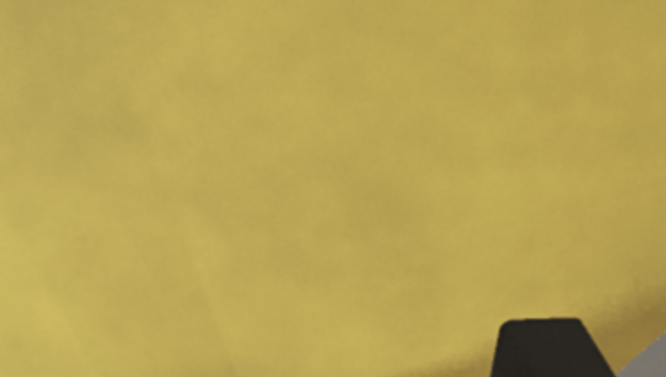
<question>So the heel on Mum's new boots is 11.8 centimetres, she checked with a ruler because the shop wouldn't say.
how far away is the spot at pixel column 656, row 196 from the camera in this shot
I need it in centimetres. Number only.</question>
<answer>40.8</answer>
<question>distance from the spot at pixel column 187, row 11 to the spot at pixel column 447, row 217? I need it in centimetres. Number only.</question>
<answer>13.8</answer>
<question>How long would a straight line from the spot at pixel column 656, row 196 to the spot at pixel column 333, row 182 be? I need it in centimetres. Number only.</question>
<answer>13.1</answer>
